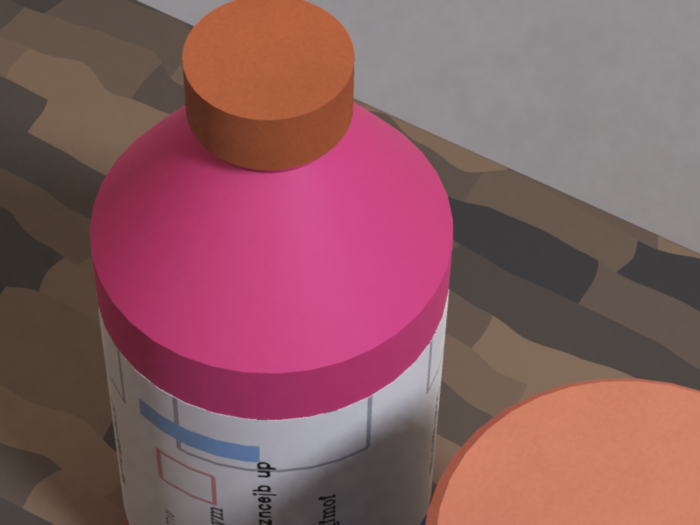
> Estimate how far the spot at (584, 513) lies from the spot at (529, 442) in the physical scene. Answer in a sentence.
Taking depth into account, the spot at (529, 442) and the spot at (584, 513) are 1.6 cm apart.
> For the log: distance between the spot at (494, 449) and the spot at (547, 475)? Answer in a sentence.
In the real scene, the spot at (494, 449) and the spot at (547, 475) are separated by 1 cm, point to point.
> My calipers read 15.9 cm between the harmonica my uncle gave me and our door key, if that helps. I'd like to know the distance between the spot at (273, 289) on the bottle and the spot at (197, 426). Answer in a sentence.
A string stretched from the spot at (273, 289) on the bottle to the spot at (197, 426) would measure 3.8 cm.
